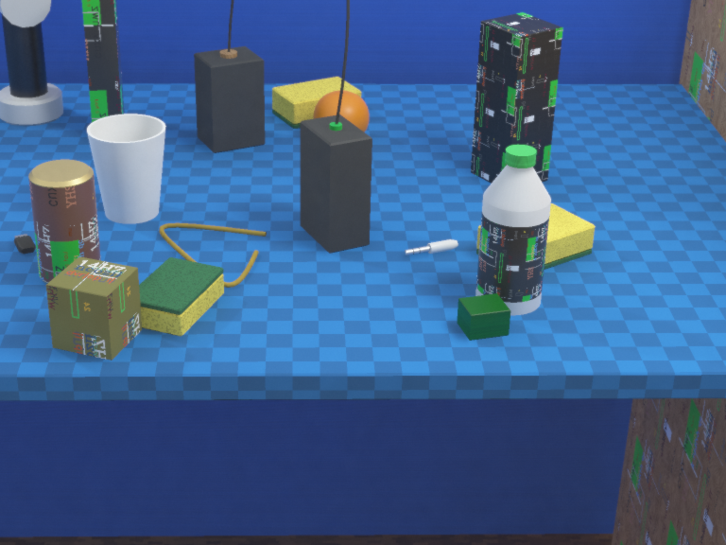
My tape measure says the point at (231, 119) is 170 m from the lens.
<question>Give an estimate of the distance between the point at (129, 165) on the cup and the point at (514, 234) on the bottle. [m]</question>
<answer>0.45 m</answer>
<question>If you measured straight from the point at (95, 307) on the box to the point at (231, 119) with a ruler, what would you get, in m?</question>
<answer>0.53 m</answer>
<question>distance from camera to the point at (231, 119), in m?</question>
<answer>About 1.68 m, going by the photo. Is 170 m a typo?</answer>
